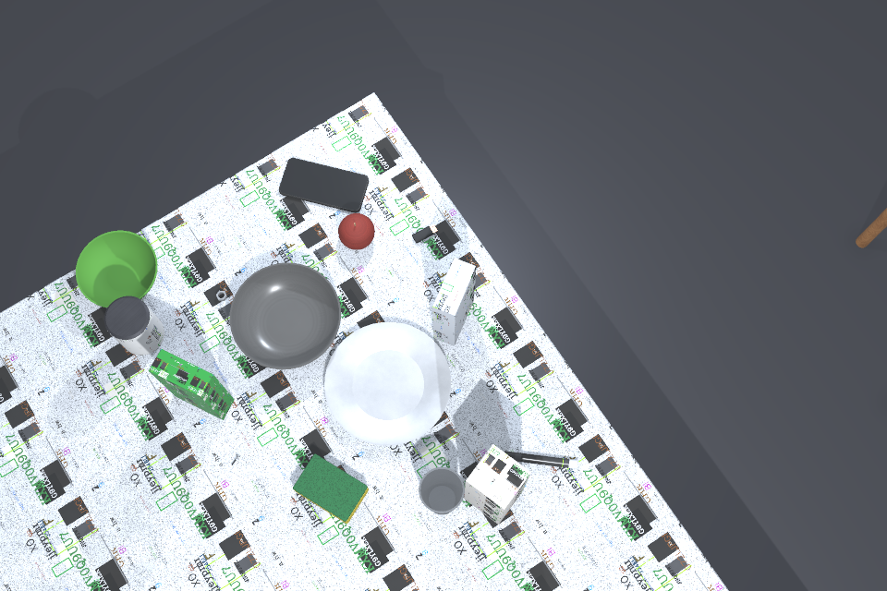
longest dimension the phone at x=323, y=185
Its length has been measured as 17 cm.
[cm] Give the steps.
Actual size = 17.0 cm (given)
So the length is 17.0 cm.
